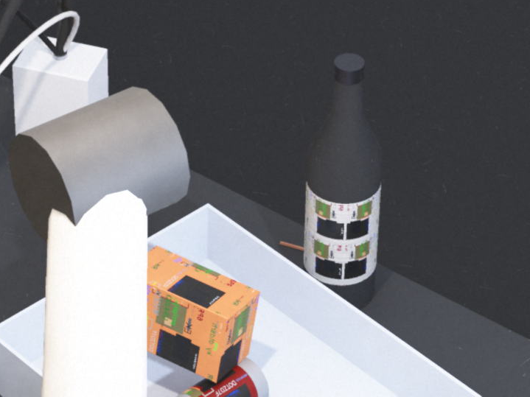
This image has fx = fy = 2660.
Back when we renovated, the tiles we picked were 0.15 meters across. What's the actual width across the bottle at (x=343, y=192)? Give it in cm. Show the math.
Distance: about 270.2 cm
Endpoints: (307, 179), (380, 182)
Size in the image = sqrt((380 - 307)^2 + (182 - 179)^2) = 73 px
Actual size = distance * size in the image / focal length = 270.2 * 73 / 2660 = 7.4 cm
